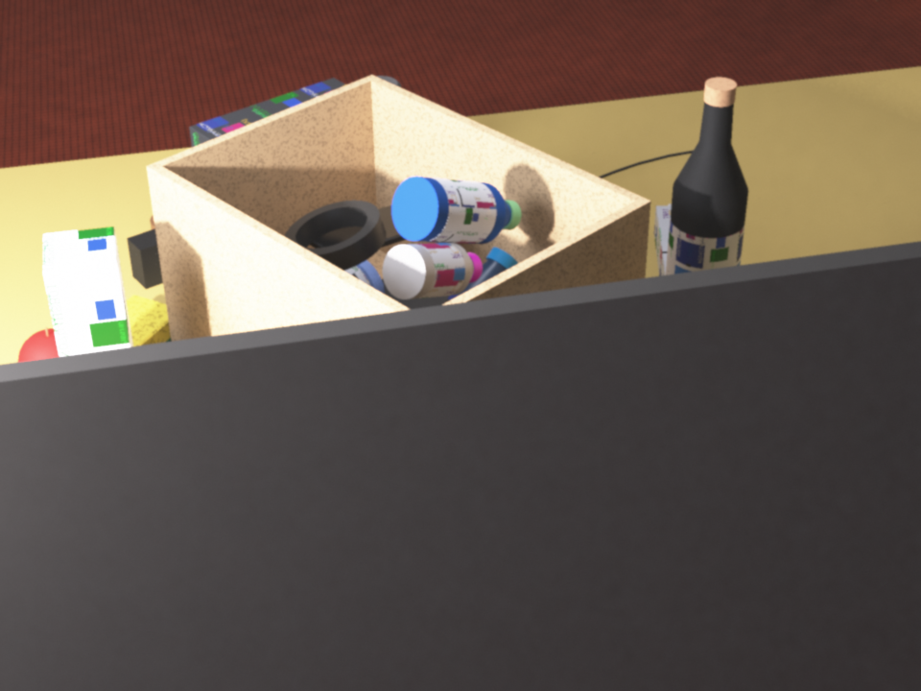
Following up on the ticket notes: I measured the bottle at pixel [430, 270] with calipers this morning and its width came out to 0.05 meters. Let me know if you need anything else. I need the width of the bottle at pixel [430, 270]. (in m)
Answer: 0.05 meters.
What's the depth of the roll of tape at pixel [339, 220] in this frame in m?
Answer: Approximately 1.58 meters.
